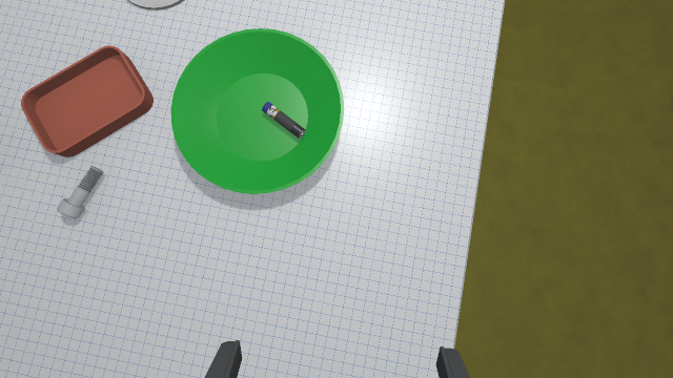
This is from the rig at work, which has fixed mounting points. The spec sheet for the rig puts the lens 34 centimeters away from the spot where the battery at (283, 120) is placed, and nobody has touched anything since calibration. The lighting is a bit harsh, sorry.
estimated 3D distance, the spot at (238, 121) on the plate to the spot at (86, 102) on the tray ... 14.9 centimeters
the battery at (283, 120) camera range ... 34 centimeters
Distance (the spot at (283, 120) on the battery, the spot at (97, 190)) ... 18.7 centimeters
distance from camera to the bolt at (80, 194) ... 33.2 centimeters
